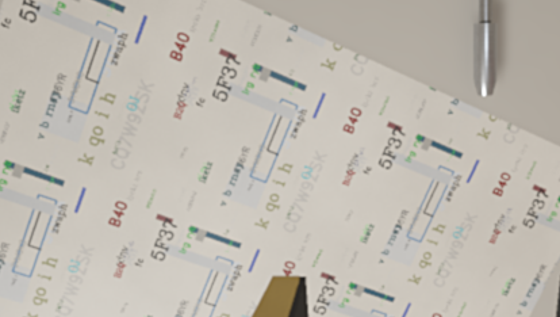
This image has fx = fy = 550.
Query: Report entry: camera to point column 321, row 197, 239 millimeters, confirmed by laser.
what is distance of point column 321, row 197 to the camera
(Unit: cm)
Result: 23.9
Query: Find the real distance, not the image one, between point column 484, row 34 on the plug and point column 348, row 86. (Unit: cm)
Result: 6
